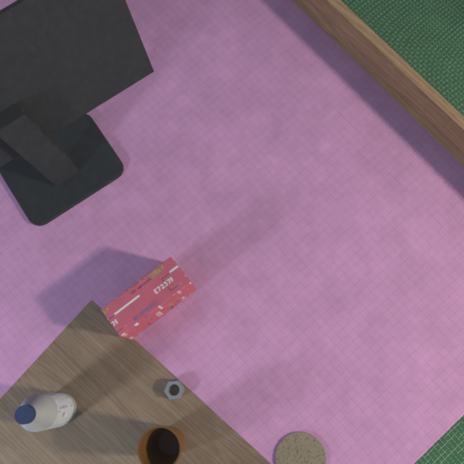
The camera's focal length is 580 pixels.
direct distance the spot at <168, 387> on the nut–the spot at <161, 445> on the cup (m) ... 0.105
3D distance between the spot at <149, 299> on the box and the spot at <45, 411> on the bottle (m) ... 0.25
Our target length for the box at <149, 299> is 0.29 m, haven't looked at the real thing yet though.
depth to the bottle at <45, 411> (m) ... 0.971
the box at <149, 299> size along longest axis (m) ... 0.157
